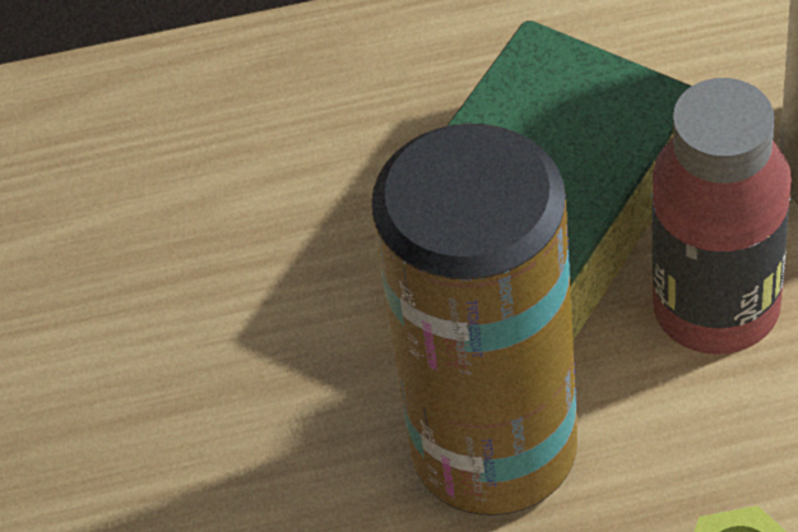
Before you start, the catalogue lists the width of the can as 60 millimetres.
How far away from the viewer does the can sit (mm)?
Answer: 789
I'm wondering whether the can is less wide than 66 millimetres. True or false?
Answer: True.
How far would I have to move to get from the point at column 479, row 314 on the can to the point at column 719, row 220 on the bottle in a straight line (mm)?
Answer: 120
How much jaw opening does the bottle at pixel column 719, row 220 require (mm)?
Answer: 48
